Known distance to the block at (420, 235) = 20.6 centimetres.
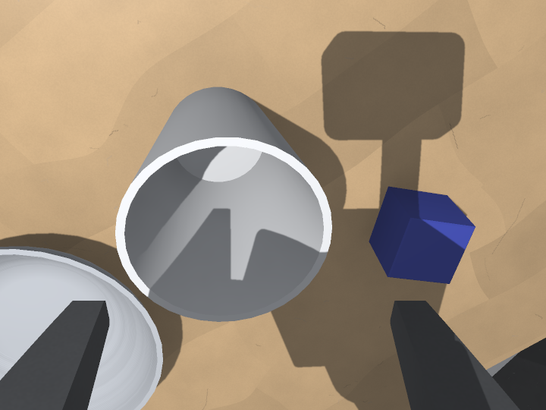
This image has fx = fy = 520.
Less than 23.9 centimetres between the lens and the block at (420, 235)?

Yes.

